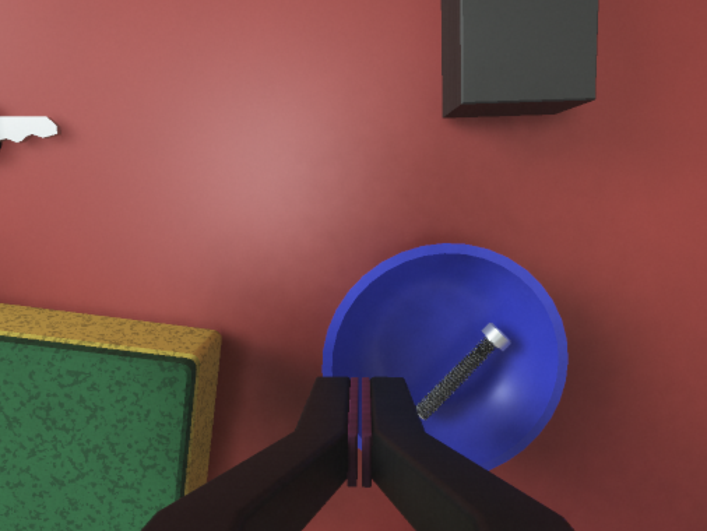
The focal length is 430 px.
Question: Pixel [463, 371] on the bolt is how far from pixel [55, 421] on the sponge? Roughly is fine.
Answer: about 0.12 m

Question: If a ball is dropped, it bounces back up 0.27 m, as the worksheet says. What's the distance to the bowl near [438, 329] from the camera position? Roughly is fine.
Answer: about 0.15 m

